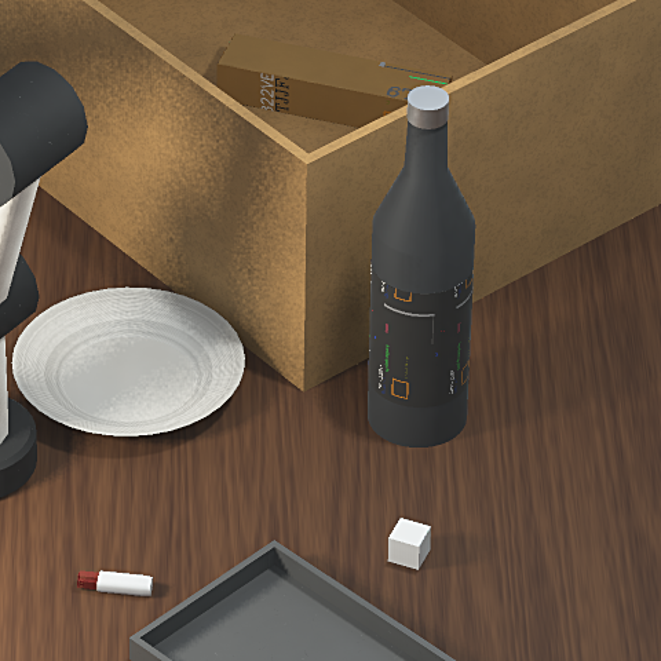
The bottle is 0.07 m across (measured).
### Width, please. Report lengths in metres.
0.07

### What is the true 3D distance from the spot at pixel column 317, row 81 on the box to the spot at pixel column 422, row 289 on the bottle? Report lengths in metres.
0.41

